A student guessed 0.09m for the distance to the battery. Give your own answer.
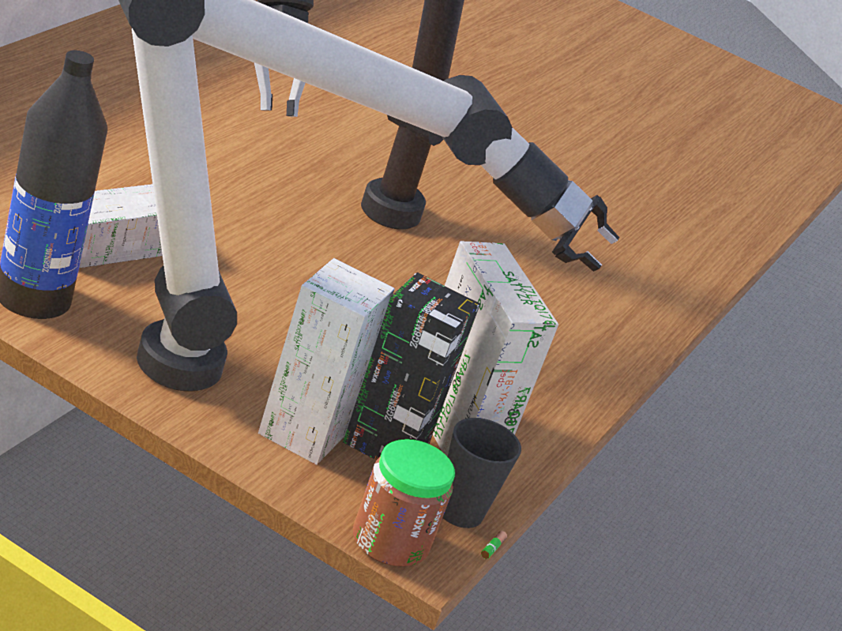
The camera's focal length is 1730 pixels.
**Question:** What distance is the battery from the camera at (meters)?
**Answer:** 1.82m

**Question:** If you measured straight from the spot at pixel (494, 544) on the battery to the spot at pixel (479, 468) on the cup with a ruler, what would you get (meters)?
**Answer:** 0.09m

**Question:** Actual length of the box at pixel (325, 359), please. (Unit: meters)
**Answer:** 0.21m

